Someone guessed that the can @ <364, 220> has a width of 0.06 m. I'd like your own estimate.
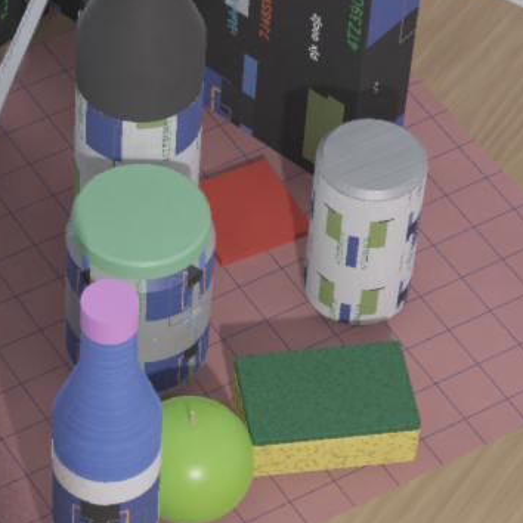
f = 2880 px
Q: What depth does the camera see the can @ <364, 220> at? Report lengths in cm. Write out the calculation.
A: Actual size ≈ 6.3 cm
Edge pixels: (311, 215), (417, 229)
Apparent size = √((417 − 311)² + (229 − 215)²) = 107 px
Distance = focal length × actual size ÷ apparent size = 2880 × 6.3 ÷ 107 = 169.6 cm
